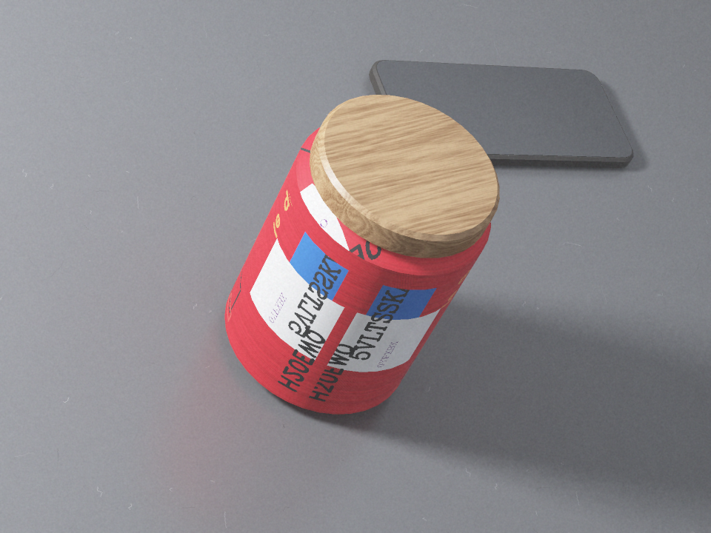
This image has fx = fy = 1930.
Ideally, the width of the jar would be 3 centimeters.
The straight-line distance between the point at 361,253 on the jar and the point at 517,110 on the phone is 28.3 centimeters.
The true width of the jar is 8.8 centimeters.
